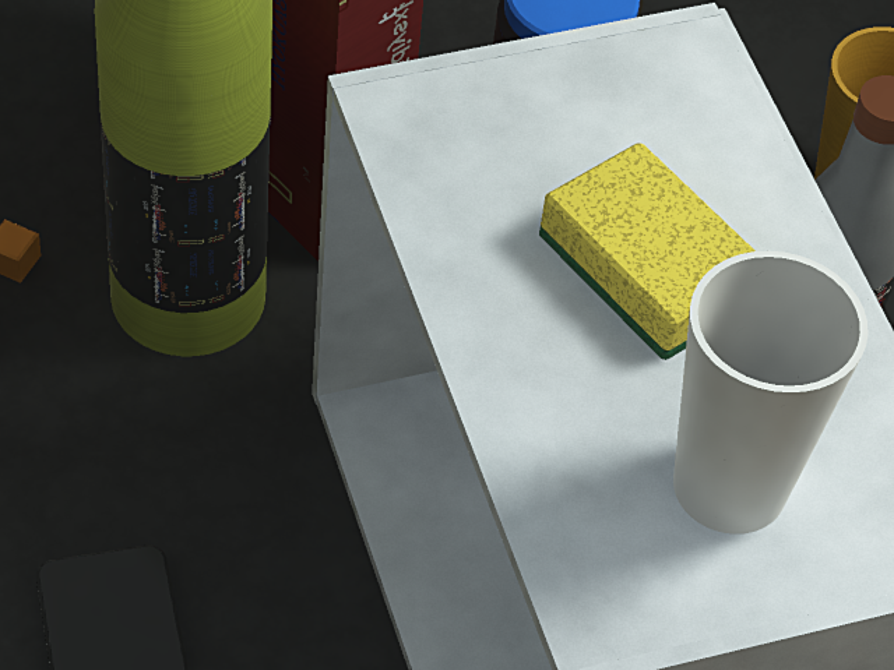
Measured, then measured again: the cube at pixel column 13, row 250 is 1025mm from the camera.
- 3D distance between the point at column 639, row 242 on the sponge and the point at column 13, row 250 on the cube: 324mm
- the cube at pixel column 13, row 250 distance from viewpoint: 1025mm
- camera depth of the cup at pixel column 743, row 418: 695mm
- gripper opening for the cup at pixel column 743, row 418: 44mm
